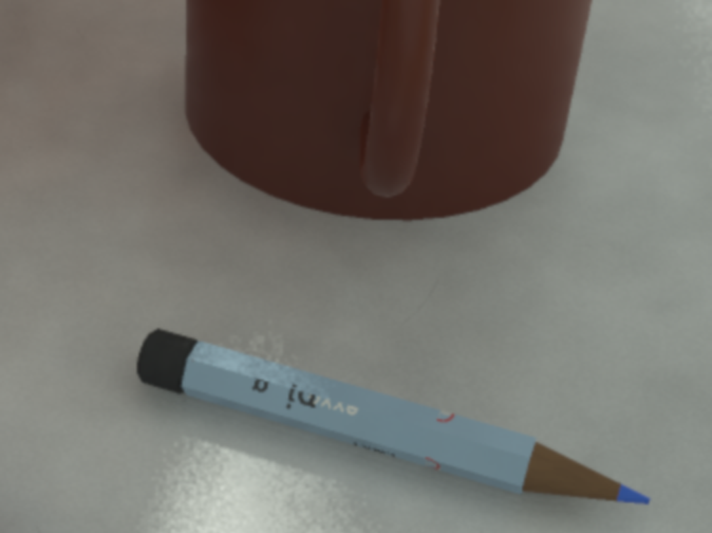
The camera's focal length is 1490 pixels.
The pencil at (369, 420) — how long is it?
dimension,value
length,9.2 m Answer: 9.2 m can't be right. It looks like about 9.2 centimeters.
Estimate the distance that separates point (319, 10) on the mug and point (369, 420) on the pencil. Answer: 8.4 centimeters.
